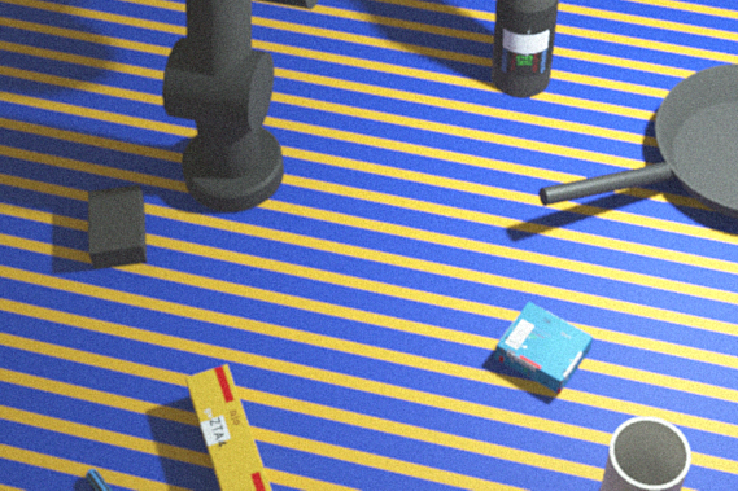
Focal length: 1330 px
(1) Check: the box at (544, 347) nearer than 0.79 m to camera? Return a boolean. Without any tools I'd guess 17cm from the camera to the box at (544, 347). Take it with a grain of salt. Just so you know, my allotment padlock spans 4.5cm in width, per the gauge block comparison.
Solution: false
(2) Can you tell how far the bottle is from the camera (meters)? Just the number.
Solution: 1.56
